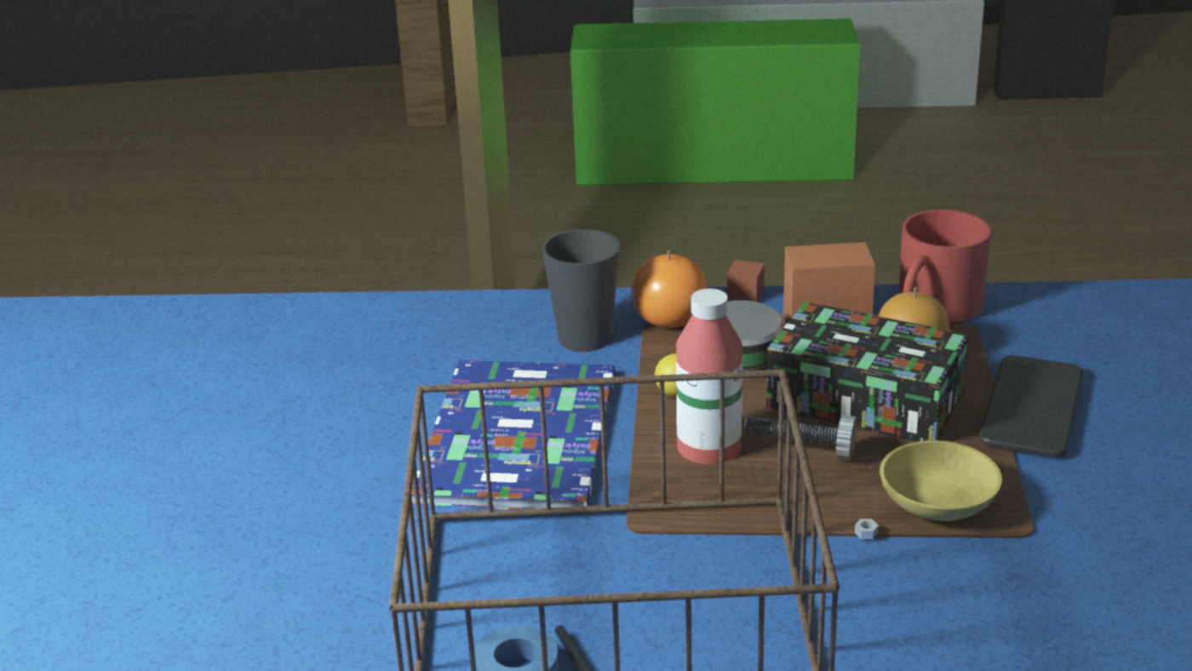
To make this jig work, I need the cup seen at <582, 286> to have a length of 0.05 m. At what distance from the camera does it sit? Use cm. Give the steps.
Real size ≈ 12.0 cm
Endpoints: (580, 229), (580, 351)
Size in pixels = 351 - 229 = 122 px
Focal length ≈ 1640 px
Distance = focal length × real size / size in pixels = 1640 × 12.0 / 122 = 161.3 cm
